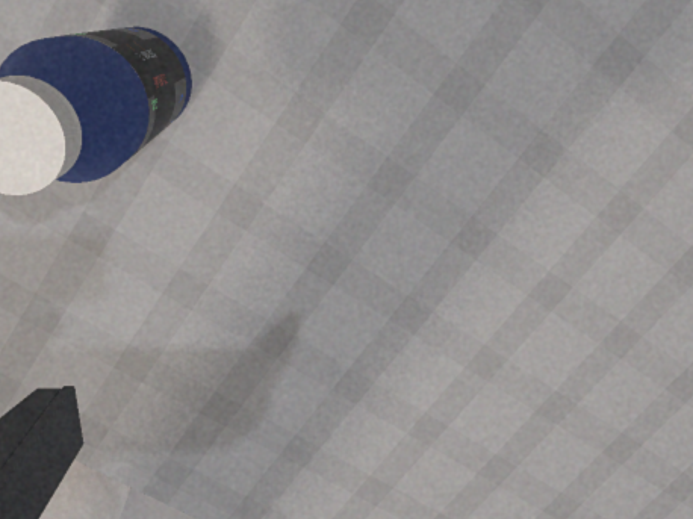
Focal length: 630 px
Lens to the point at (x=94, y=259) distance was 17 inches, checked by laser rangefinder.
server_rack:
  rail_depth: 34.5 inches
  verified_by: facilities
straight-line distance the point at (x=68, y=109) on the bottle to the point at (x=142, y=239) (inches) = 8.2
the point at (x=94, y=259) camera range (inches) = 17
